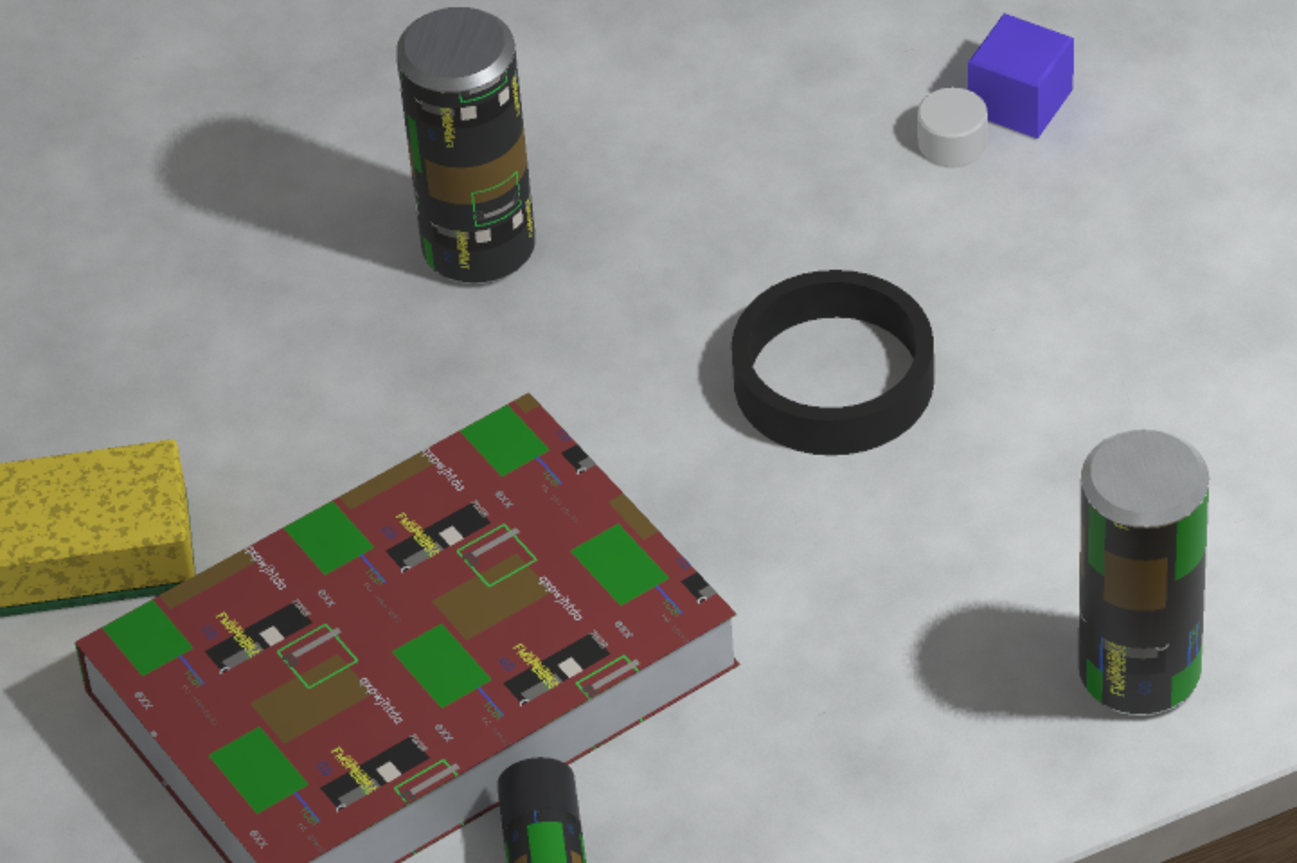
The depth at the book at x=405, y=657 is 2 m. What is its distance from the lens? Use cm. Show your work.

Depth = 200.0 cm (your figure)
No estimate is needed, so the answer is 200.0 cm.
